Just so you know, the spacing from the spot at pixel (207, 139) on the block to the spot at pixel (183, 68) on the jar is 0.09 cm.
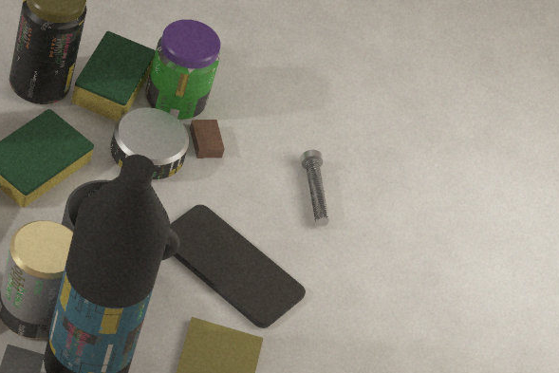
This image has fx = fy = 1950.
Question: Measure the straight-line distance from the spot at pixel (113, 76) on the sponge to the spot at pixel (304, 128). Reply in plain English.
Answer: About 0.23 m, straight-line.

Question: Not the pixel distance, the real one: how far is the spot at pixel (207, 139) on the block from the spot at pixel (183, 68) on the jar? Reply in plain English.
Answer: I think there's been a mix-up: it looks like 0.09 m, not 0.09 cm.

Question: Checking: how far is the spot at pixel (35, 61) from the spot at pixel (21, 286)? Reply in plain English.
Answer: Straight line: 0.32 m.

